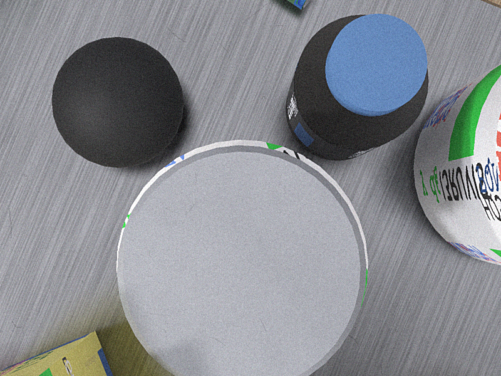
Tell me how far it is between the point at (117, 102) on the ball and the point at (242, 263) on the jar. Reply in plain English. ~10.6 centimetres
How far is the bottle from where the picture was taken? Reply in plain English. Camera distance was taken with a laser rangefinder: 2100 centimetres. Roughly 24.5 centimetres. The 2100 centimetres figure must have the wrong number or unit.
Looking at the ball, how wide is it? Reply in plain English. Probably around 5.2 centimetres.
